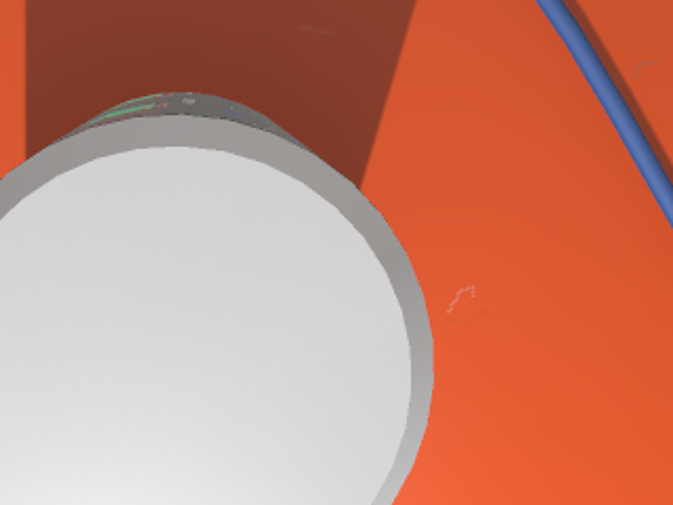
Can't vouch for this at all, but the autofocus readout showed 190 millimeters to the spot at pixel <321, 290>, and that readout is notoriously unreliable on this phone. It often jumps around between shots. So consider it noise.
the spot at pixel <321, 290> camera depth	153 millimeters
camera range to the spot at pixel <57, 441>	152 millimeters
